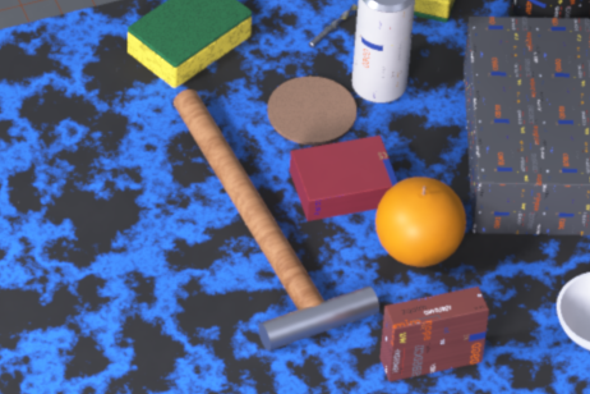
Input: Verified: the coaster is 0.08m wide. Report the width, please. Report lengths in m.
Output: 0.08m.
